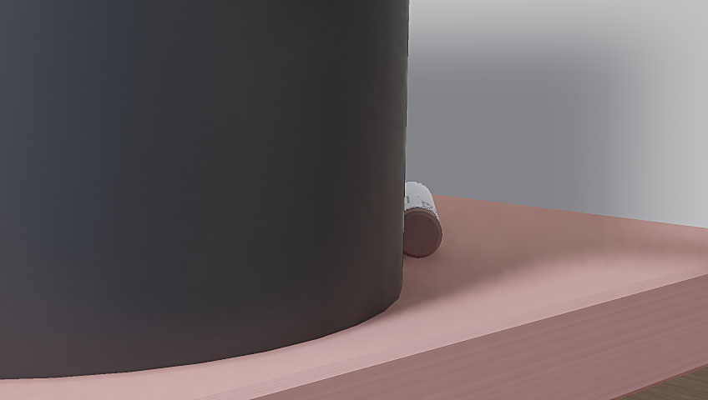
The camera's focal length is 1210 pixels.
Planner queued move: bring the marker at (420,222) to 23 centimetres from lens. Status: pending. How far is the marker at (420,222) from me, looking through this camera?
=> 34.6 centimetres.
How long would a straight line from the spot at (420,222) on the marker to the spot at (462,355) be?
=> 8.7 centimetres.
